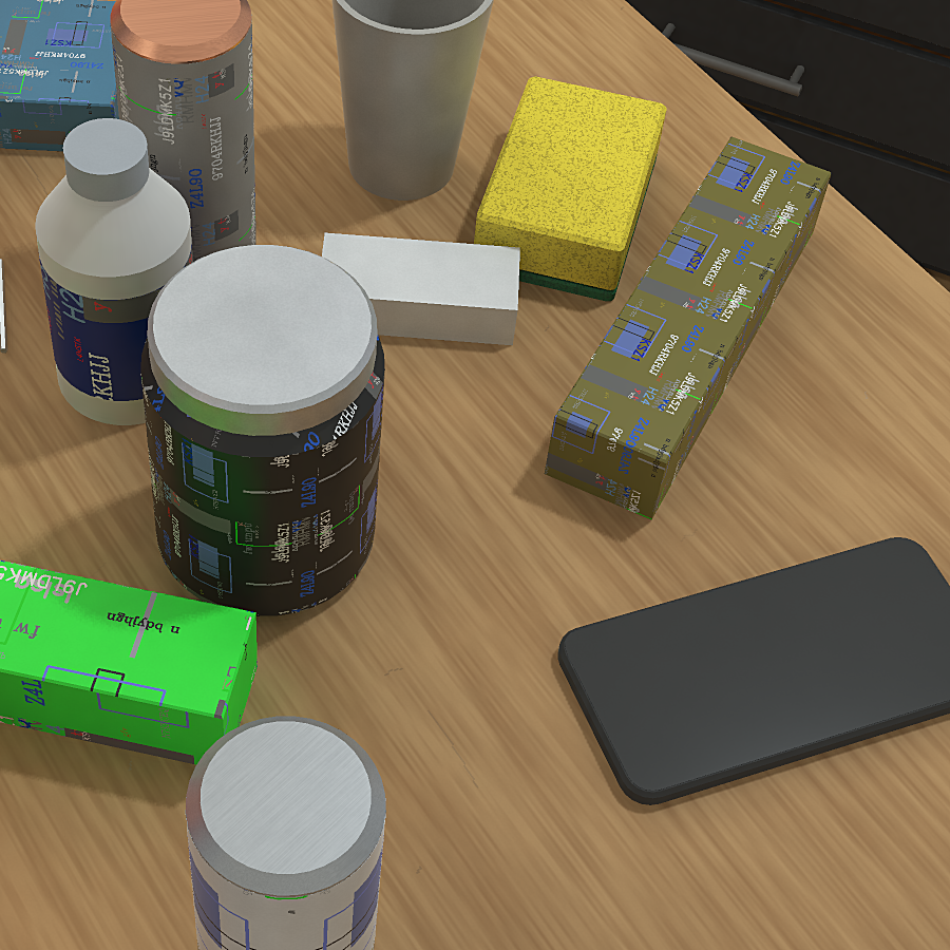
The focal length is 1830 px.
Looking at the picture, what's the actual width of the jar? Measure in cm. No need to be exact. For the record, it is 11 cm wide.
11
